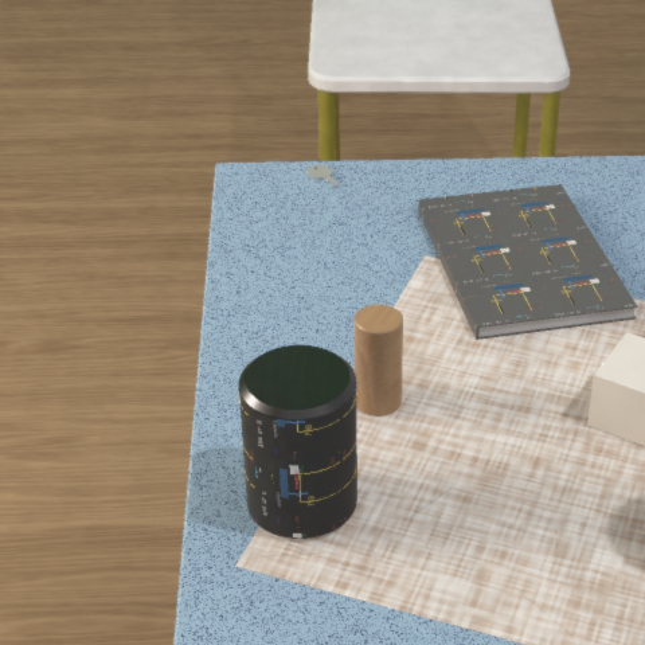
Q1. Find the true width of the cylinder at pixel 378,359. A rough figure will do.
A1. roughly 3 cm

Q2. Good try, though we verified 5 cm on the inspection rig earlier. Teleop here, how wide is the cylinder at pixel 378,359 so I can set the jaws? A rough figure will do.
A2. 5 cm

